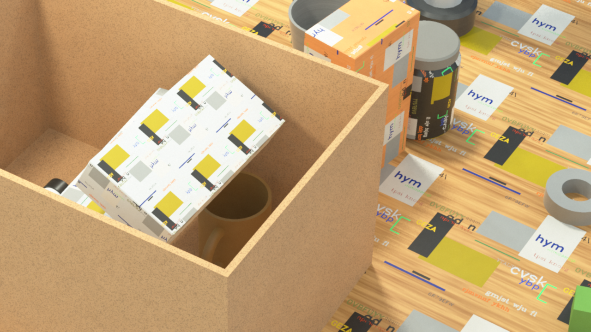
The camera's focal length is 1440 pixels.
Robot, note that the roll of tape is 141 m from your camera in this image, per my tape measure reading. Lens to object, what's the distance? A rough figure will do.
That 141 m doesn't fit this picture. I'd estimate 141 cm.
